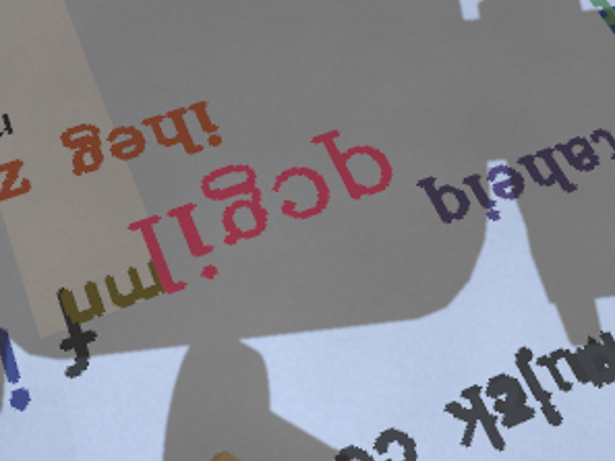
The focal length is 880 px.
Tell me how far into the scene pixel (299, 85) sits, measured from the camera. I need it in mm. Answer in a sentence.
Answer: The depth is 143 mm.
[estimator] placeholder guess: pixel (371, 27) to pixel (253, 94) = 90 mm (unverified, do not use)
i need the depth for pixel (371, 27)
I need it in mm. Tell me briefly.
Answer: About 149 mm from the camera.
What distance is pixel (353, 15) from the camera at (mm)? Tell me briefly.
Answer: Around 150 mm.
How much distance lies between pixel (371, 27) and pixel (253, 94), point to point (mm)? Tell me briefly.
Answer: Looks like 25 mm.
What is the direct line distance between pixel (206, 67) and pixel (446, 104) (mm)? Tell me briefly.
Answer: approx 40 mm
